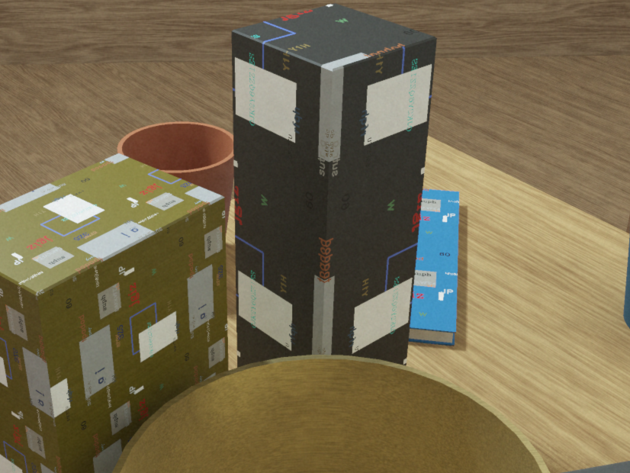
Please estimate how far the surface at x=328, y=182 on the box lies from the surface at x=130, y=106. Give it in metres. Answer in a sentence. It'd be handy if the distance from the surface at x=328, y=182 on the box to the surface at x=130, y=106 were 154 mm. That's roughly 2.946 m.
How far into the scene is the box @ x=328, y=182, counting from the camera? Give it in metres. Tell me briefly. About 0.442 m from the camera.
